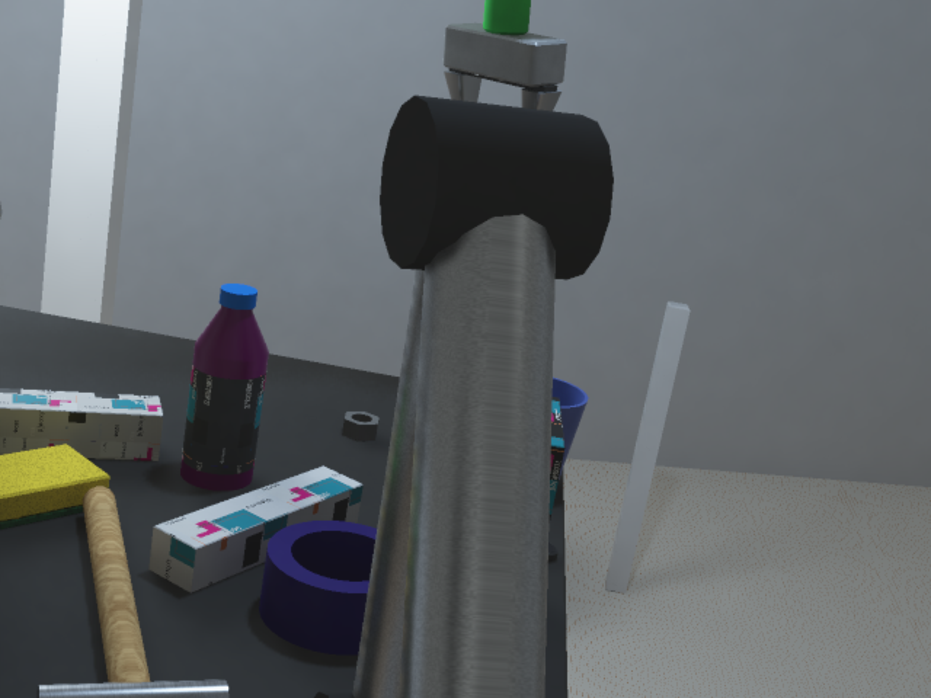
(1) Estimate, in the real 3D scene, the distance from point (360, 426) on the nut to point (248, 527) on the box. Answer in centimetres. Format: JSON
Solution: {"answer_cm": 29.5}
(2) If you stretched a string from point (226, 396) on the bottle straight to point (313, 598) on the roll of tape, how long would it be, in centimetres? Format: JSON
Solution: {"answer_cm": 25.4}
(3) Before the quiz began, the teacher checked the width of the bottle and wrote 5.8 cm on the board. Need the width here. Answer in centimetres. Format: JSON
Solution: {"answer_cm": 5.8}
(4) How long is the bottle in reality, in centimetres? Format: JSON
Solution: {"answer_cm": 17.3}
